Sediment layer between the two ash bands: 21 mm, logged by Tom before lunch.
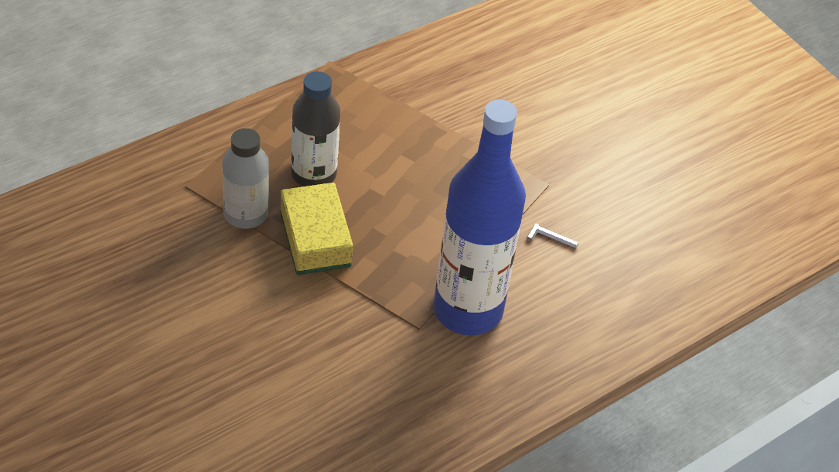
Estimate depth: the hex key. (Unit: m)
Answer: 1.75m.
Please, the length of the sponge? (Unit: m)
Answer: That's around 0.1m.
